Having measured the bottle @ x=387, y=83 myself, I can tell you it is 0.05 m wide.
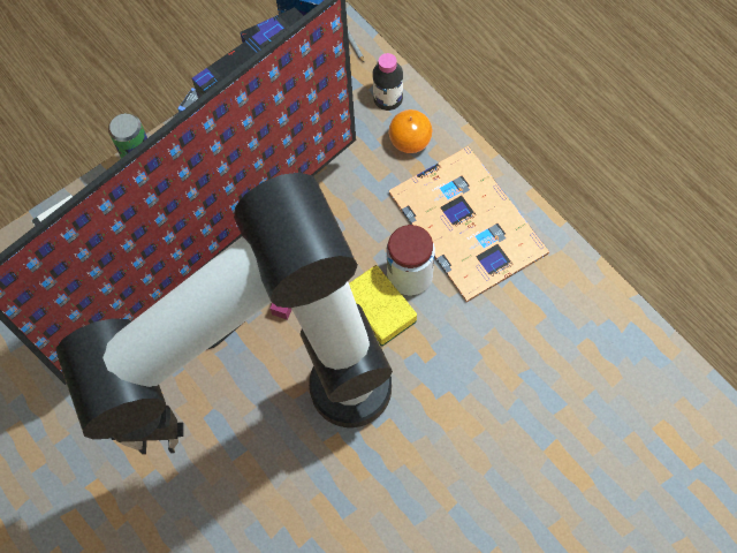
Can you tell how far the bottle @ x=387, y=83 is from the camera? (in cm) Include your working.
True size ≈ 5.0 cm (from the question)
Edge pixels: (373, 81), (402, 81)
Size in pixels = 402 − 373 = 29 px
Focal length ≈ 1000 px
Depth = focal length × true size ÷ size in pixels = 1000 × 5.0 ÷ 29 = 172.4 cm
